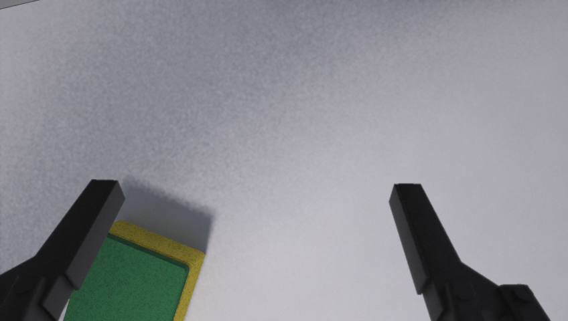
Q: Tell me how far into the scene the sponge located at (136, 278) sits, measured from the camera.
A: 0.23 m
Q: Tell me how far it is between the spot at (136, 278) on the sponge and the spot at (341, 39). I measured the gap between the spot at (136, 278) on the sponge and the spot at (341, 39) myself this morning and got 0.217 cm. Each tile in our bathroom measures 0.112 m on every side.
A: I think there's been a mix-up: it looks like 0.217 m, not 0.217 cm.
